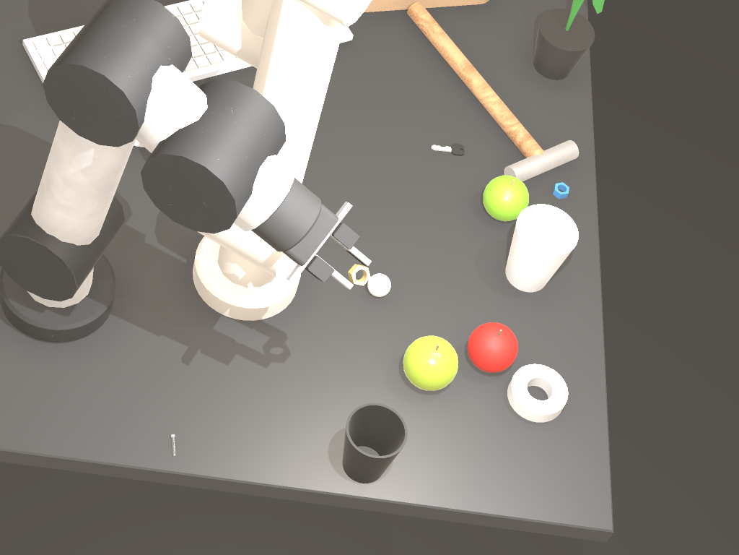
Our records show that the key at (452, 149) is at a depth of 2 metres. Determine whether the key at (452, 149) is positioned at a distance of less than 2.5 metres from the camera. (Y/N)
Y

